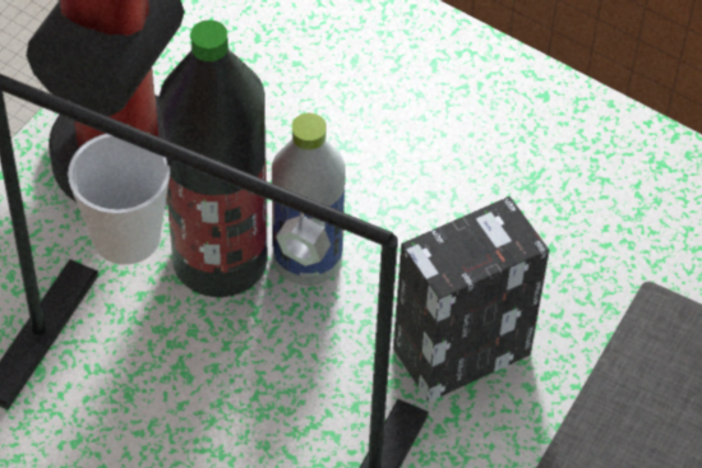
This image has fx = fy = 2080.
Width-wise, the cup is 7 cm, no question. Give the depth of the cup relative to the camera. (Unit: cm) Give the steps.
Actual size ≈ 7.0 cm (from the question)
Endpoints: (73, 193), (164, 206)
Size in the image = √((164 − 73)² + (206 − 193)²) = 92 px
Depth = focal length × actual size ÷ size in the image = 2080 × 7.0 ÷ 92 = 158.3 cm
